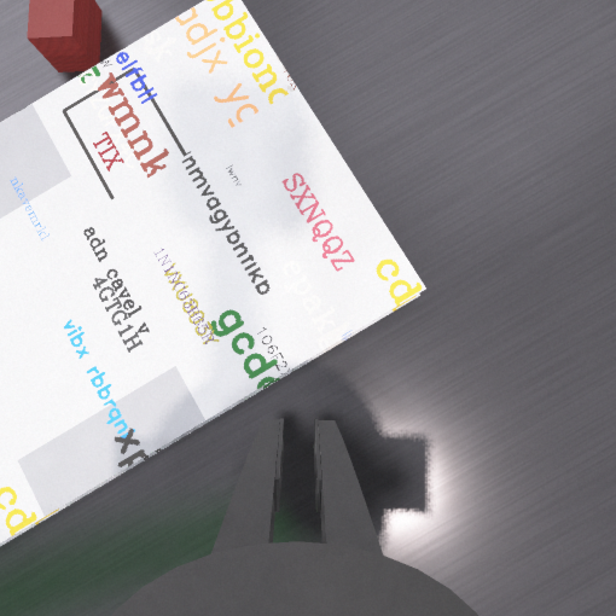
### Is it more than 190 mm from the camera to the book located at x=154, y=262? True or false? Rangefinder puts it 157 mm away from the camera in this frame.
false

